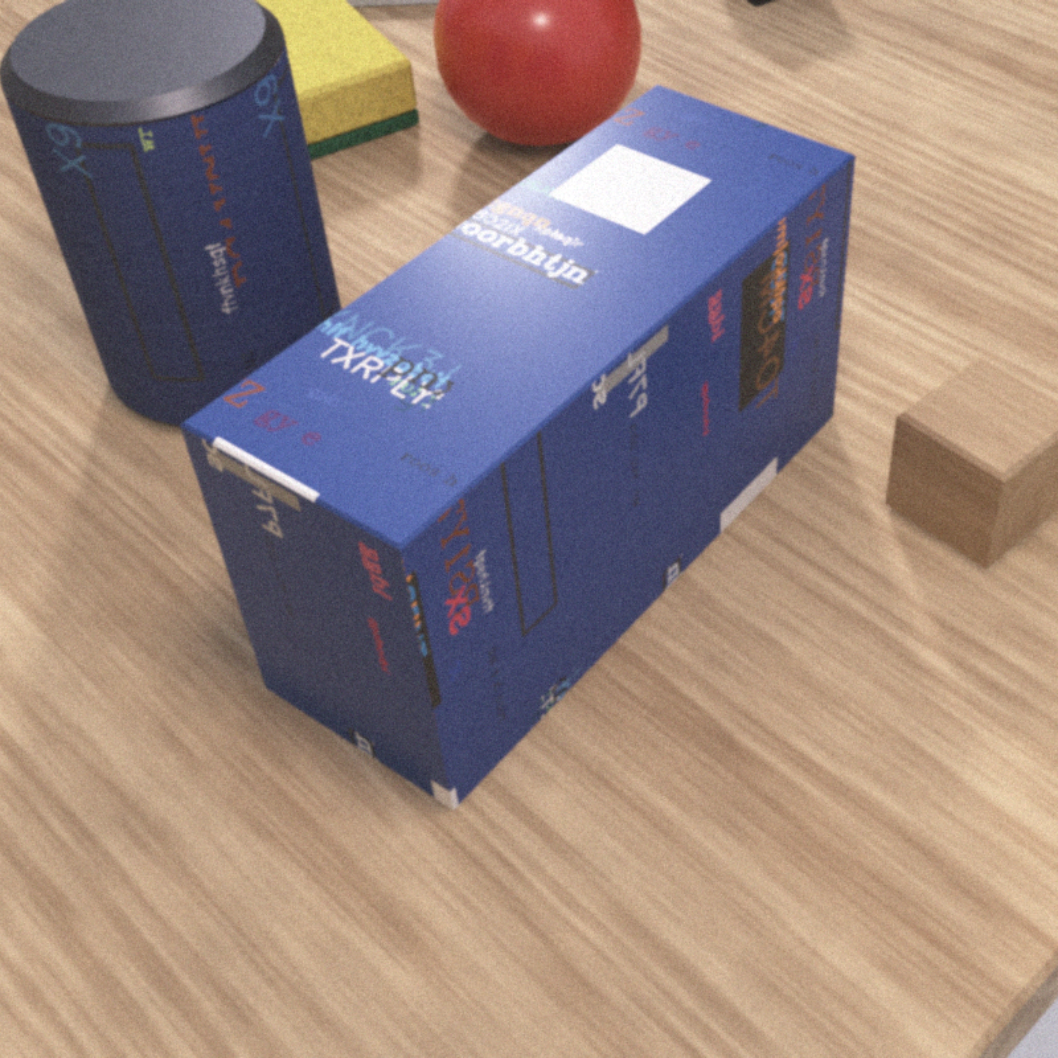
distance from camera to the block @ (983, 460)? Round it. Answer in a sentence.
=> It's 39 cm away.
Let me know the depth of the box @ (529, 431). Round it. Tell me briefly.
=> Roughly 32 cm from the viewpoint.
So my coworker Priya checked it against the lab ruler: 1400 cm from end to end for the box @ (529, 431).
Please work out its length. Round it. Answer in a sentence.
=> 1400 cm can't be right. It looks like about 19 cm.
